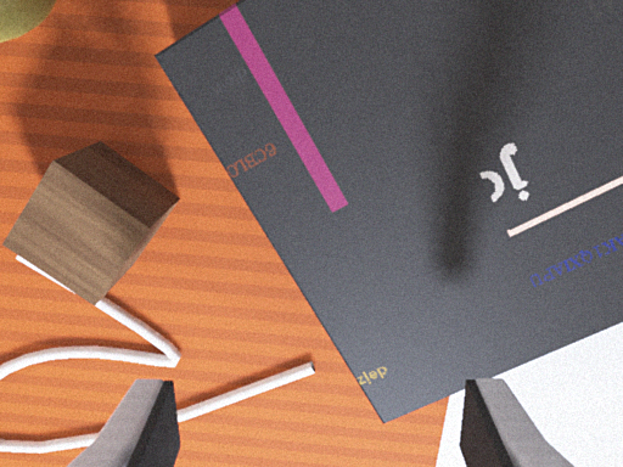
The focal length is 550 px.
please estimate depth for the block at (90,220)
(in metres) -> 0.137 m.
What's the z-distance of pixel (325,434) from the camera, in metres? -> 0.188 m.
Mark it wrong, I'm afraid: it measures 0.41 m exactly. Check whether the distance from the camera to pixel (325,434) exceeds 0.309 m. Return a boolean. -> True
